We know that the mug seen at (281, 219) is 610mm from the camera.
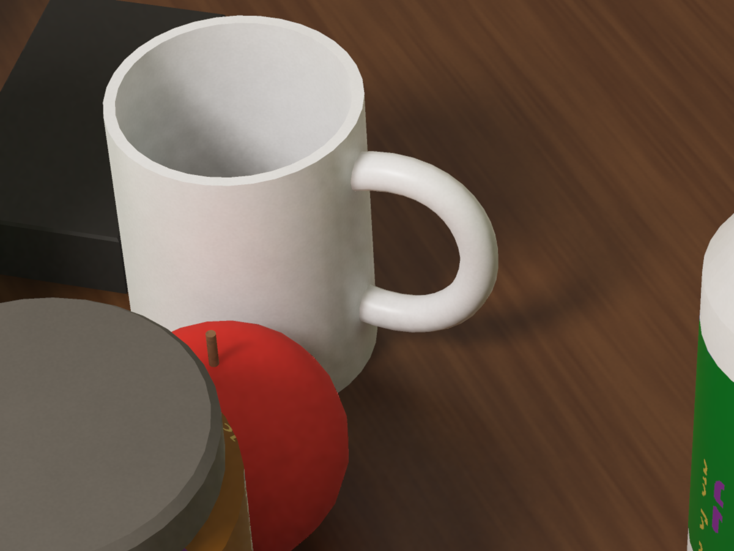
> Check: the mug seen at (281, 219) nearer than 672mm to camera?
Yes
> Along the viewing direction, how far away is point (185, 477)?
499mm
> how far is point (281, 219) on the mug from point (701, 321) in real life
101mm
